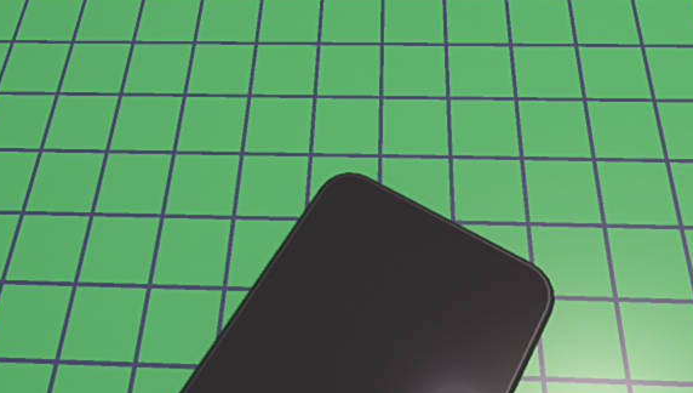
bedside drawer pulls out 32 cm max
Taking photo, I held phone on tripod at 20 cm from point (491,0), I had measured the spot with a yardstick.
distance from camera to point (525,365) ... 14 cm.
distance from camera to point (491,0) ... 20 cm.
